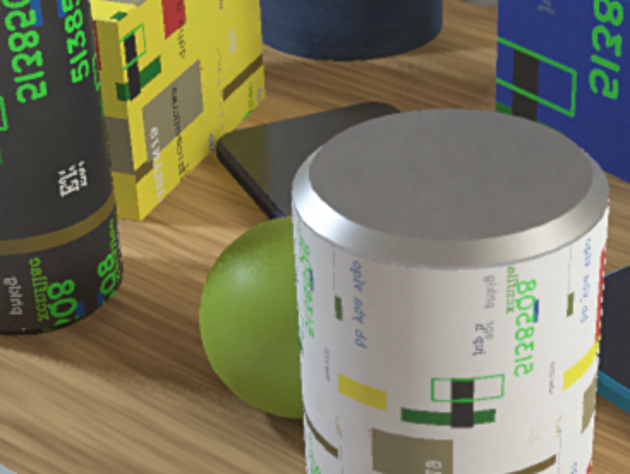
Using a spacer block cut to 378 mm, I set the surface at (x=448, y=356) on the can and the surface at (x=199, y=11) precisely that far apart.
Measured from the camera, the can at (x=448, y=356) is 468 mm away.
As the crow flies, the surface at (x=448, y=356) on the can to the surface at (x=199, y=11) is 378 mm.
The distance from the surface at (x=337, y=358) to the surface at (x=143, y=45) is 305 mm.
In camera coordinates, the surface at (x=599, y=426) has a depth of 618 mm.
